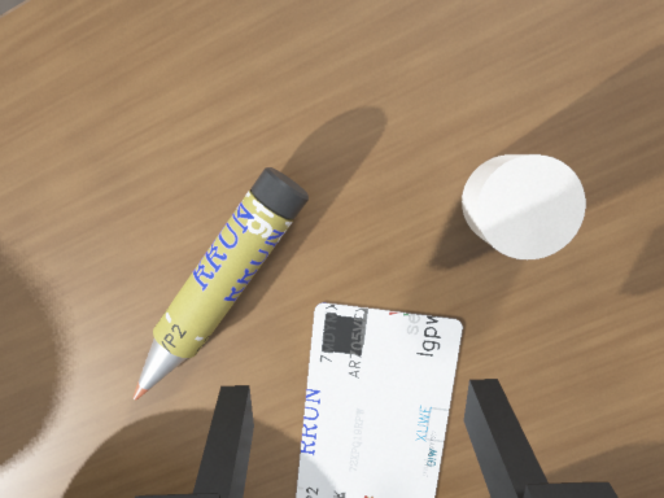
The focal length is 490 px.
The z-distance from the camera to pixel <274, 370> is 19cm.
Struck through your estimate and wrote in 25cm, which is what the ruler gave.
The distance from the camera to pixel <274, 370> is 25cm.
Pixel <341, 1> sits 21cm from the camera.
